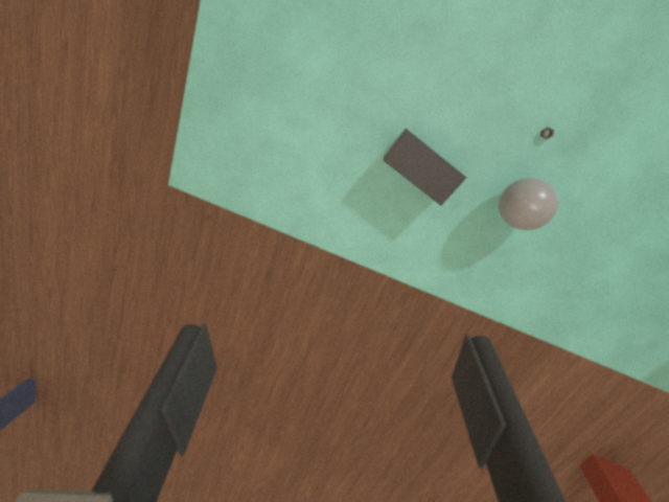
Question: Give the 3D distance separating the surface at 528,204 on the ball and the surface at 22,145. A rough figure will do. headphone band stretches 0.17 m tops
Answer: approximately 1.54 m

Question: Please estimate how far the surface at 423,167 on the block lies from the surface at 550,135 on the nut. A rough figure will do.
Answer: approximately 0.12 m

